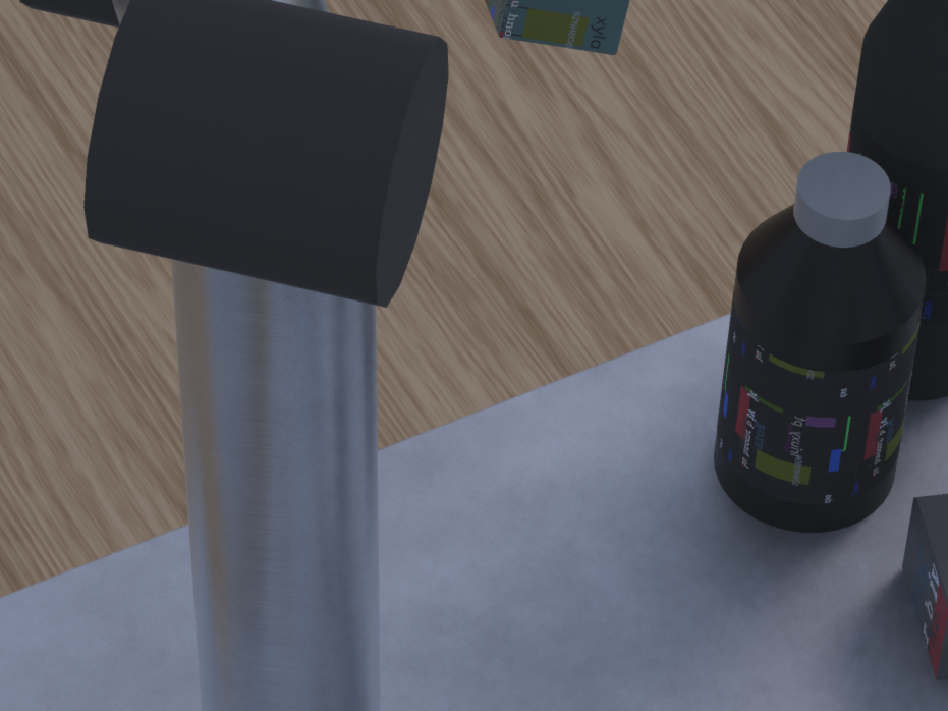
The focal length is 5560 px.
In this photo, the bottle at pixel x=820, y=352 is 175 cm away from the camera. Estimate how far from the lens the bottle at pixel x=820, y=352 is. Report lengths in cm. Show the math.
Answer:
Depth: about 175.0 cm, as given
No estimate is needed, so the answer is 175.0 cm.
